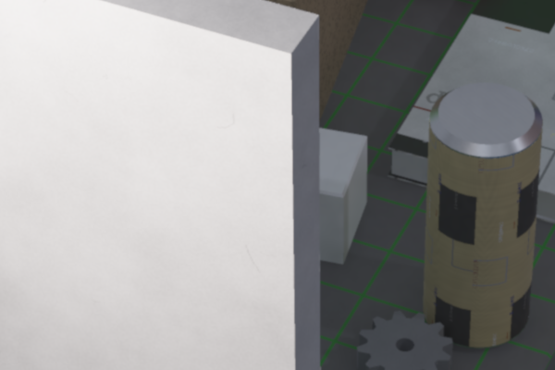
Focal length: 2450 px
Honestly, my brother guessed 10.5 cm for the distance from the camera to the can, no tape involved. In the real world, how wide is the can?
roughly 5.2 cm
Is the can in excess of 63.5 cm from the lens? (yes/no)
yes
